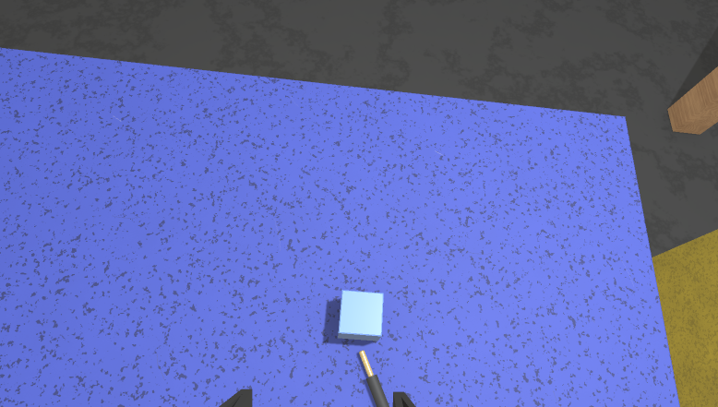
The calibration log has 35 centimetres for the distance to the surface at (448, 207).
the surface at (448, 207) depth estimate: 35 centimetres
